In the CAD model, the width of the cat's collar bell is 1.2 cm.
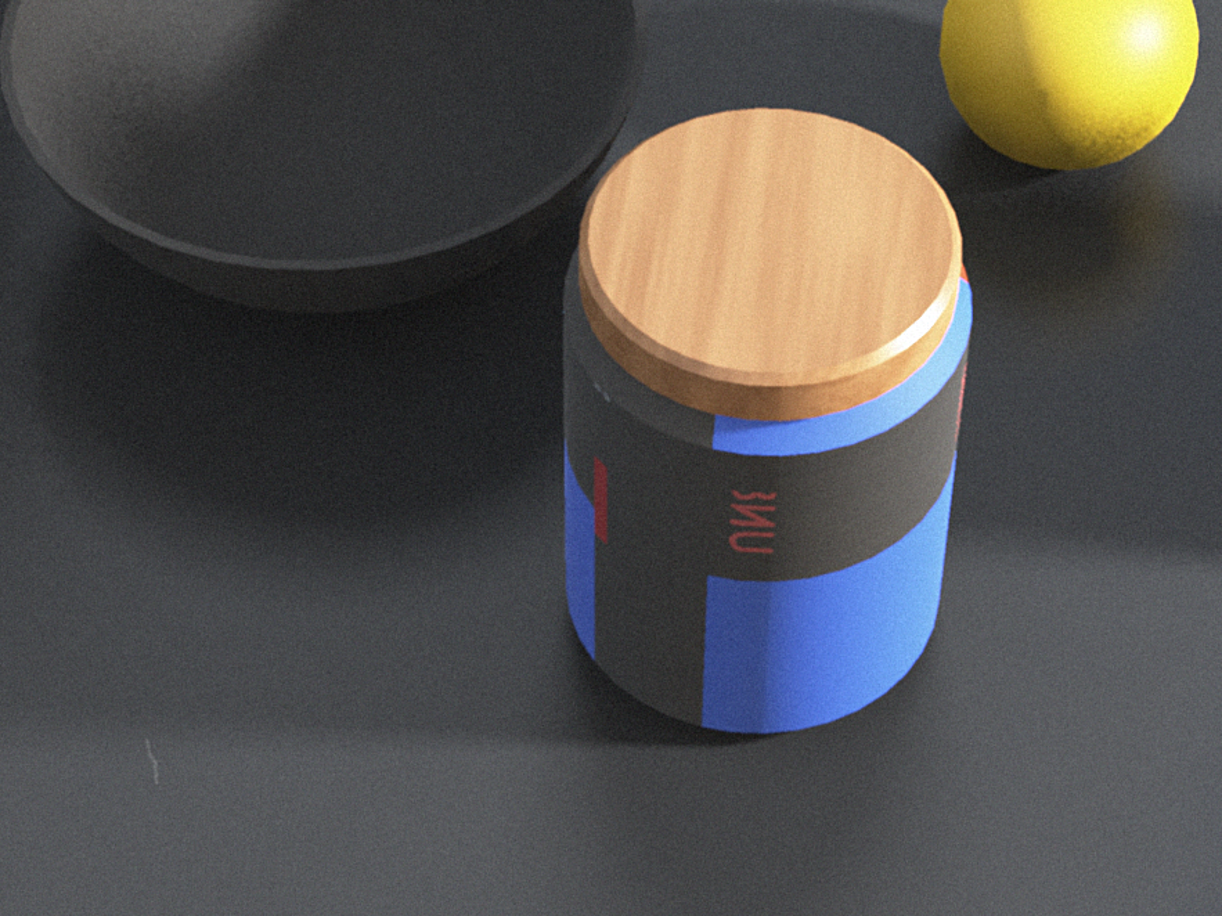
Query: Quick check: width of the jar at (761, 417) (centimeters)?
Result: 8.6 cm or so.
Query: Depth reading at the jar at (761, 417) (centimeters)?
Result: Its depth is about 76.4 cm.
